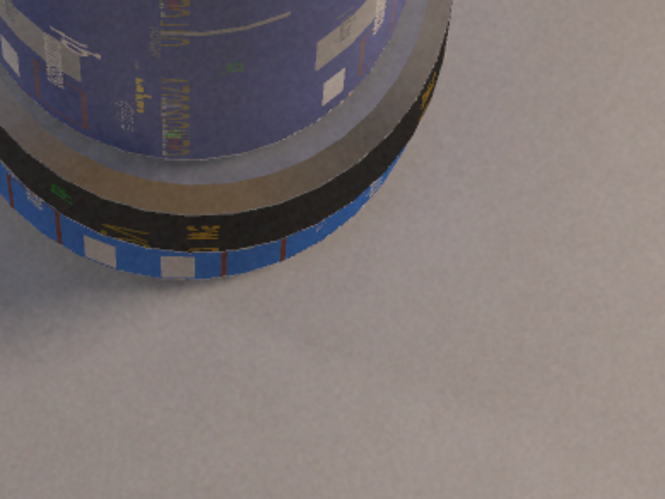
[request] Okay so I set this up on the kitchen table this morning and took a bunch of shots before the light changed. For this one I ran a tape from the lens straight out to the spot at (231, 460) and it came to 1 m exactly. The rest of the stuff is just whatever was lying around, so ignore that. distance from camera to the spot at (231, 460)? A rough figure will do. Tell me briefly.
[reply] 1 m from the camera.
